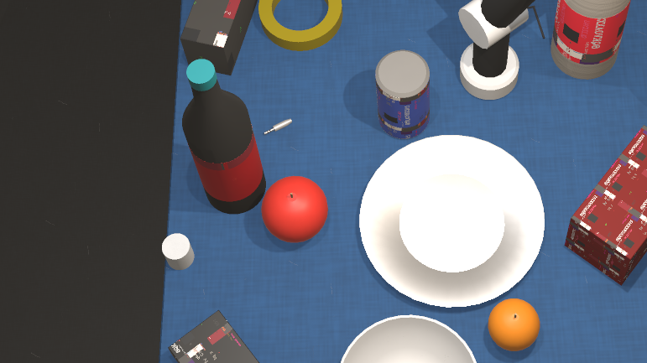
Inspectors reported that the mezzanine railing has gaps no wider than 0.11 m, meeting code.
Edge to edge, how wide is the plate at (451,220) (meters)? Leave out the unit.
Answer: 0.2
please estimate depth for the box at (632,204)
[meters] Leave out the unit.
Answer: 1.6
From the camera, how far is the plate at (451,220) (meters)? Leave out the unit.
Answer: 1.7
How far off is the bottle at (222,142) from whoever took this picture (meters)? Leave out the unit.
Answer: 1.5
